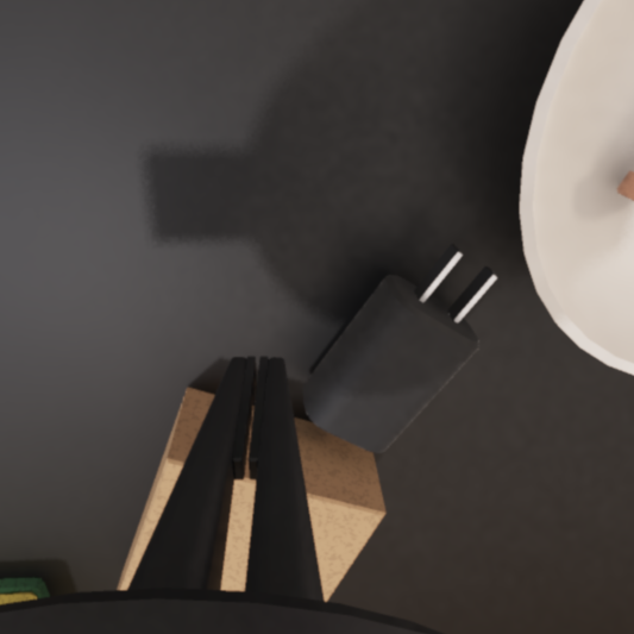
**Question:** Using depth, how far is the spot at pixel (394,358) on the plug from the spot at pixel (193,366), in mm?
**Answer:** 67

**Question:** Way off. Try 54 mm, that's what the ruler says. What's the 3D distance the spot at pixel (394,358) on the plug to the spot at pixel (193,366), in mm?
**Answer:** 54

